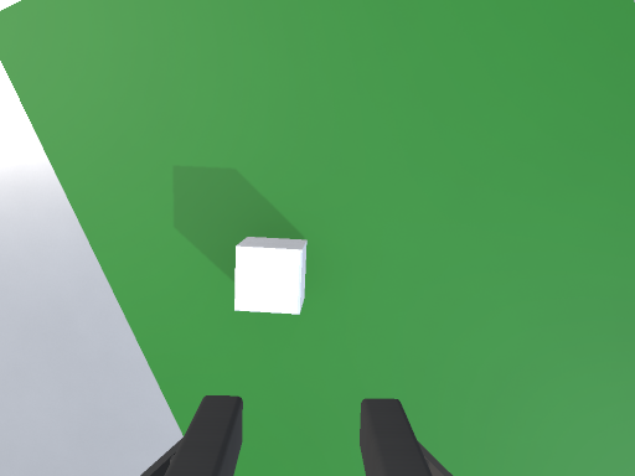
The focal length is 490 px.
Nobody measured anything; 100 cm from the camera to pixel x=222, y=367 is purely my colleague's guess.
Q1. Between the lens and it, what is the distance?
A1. Around 23 cm

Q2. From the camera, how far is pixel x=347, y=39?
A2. Around 20.5 cm

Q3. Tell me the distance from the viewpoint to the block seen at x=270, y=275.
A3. Around 19.5 cm

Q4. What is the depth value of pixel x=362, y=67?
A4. Around 20.6 cm

